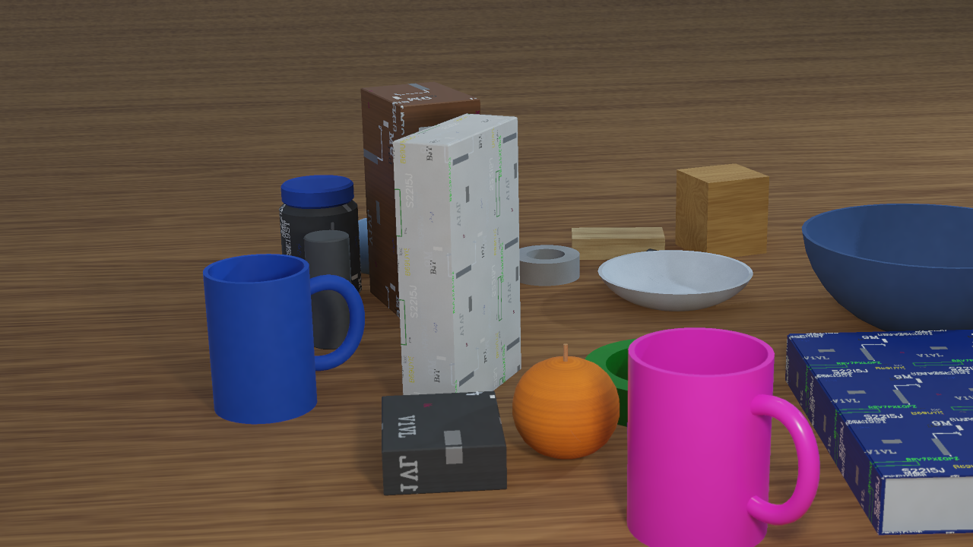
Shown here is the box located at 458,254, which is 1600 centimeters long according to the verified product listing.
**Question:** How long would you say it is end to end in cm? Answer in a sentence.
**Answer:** I think there's been a mix-up: it looks like 17 centimeters, not 1600 centimeters.

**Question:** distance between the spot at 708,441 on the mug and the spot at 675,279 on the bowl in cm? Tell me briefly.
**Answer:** Looks like 46 centimeters.

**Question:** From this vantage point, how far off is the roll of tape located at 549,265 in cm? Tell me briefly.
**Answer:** Around 112 centimeters.

